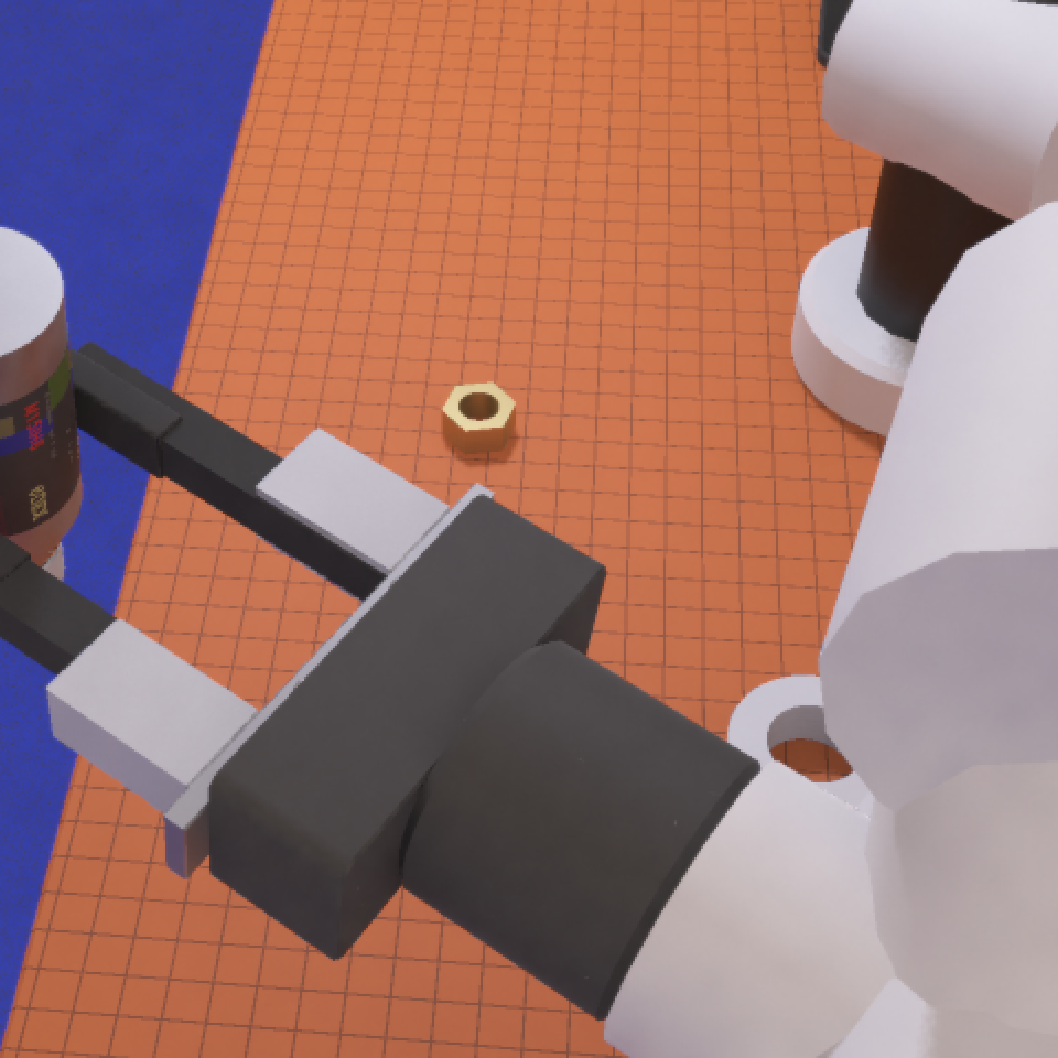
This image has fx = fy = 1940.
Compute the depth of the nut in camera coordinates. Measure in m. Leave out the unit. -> 0.777
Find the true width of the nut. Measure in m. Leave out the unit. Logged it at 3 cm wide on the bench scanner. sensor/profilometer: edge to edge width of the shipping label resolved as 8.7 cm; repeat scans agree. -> 0.03
